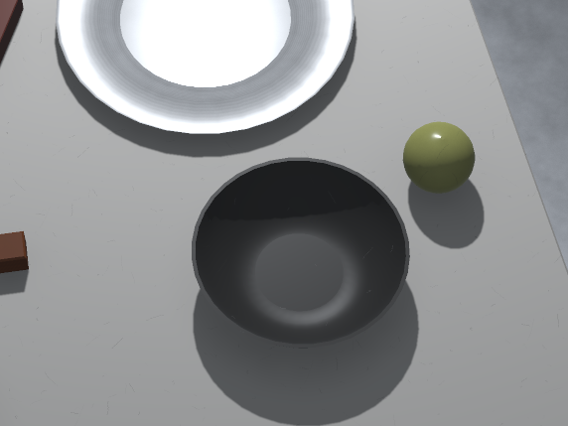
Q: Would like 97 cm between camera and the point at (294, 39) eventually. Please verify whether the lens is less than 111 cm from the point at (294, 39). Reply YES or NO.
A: NO.
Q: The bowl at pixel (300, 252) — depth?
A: 125 cm.
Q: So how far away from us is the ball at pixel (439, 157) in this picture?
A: 124 cm.
